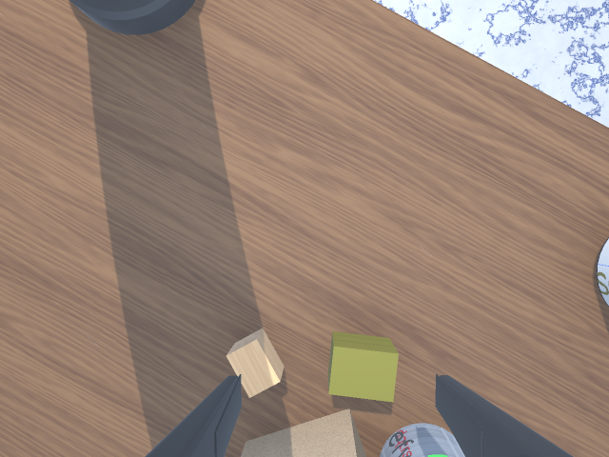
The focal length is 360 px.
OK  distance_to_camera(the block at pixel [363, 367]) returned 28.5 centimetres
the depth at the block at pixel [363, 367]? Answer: 28.5 centimetres
